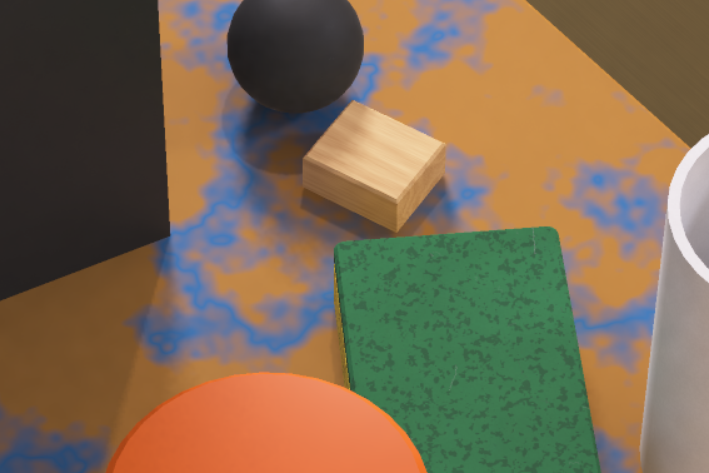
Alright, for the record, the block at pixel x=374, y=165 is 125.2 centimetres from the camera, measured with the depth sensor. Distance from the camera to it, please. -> 125.2 centimetres
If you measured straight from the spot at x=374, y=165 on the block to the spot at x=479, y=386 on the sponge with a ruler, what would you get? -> Approximately 11.4 centimetres
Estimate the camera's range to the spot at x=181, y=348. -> Approximately 122.3 centimetres
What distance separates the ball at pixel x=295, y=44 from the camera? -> Approximately 125.4 centimetres
